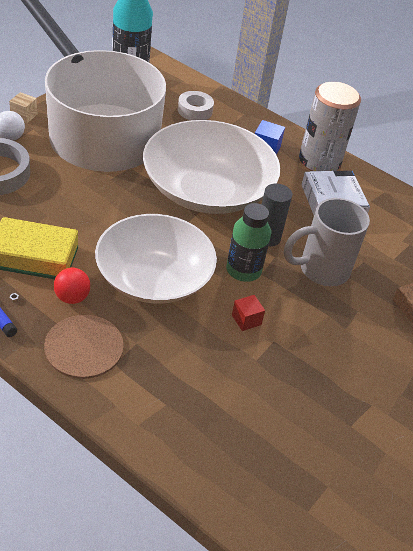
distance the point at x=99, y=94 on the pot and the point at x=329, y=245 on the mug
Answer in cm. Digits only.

47

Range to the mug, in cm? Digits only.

91.6

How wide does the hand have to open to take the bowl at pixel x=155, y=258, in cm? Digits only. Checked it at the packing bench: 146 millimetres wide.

14.6

